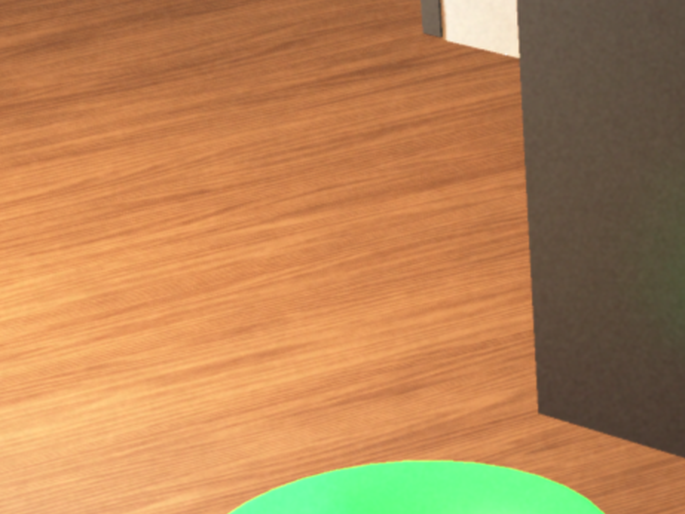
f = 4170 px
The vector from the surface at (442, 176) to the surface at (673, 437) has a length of 0.4 m.
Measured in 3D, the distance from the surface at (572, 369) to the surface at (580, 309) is 0.04 m.
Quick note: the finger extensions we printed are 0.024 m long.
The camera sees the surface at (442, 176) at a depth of 2.47 m.
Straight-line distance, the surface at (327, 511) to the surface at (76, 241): 0.42 m.
